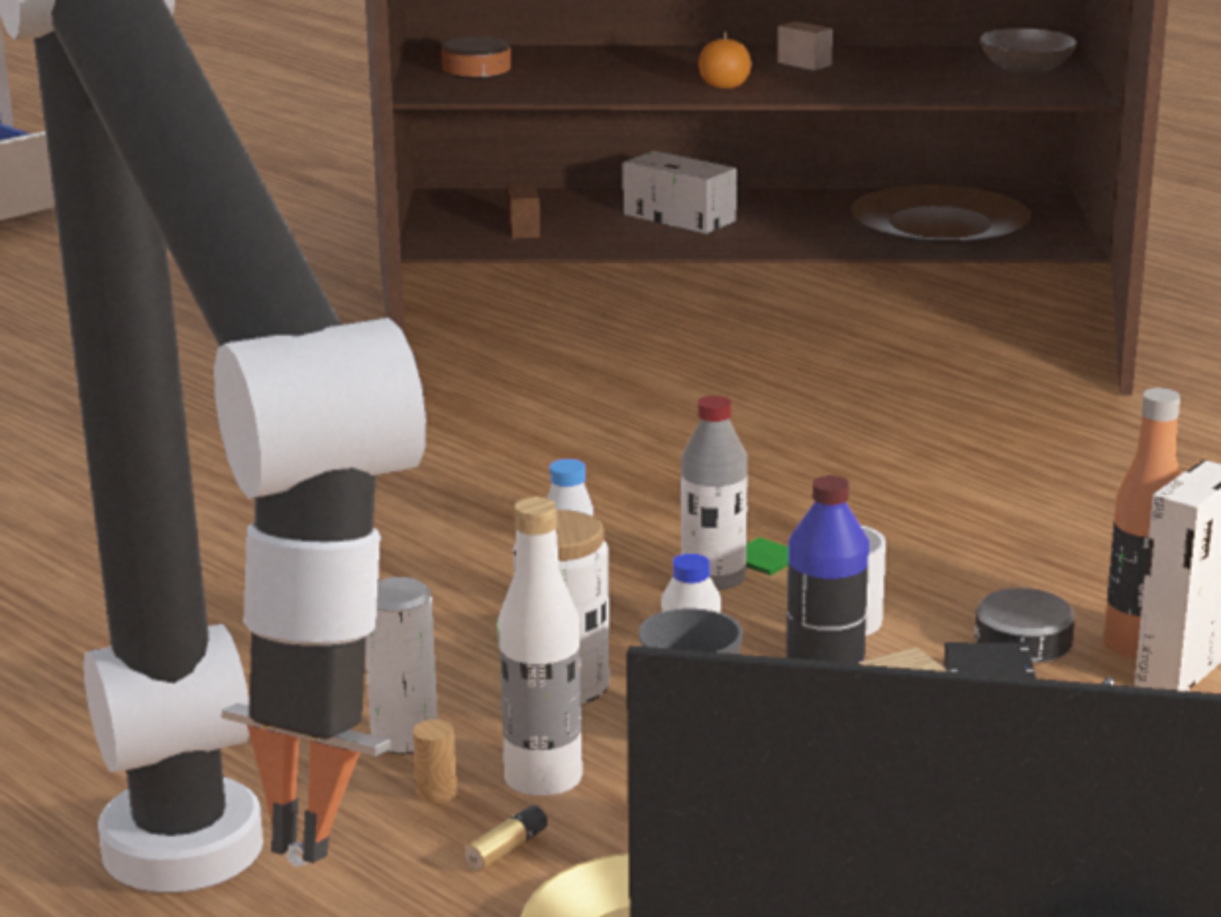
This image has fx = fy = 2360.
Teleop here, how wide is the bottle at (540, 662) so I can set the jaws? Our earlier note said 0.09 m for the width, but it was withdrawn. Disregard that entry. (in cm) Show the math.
Depth ≈ 177.1 cm
Opposite edges: (499, 647), (578, 644)
Size in the image = √((578 - 499)² + (647 - 644)²) = 79 px
Actual size = depth × size in the image / focal length = 177.1 × 79 / 2360 = 5.9 cm
